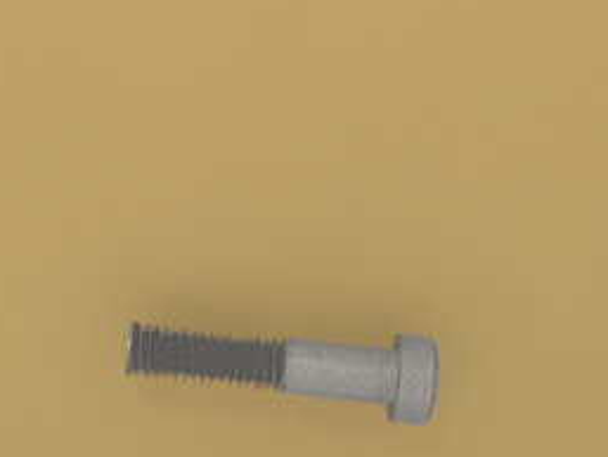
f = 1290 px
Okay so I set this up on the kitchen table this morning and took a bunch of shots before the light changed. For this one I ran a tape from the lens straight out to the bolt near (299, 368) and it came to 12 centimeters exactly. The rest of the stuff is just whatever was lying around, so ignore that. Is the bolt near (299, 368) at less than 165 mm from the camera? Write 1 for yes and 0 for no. 1
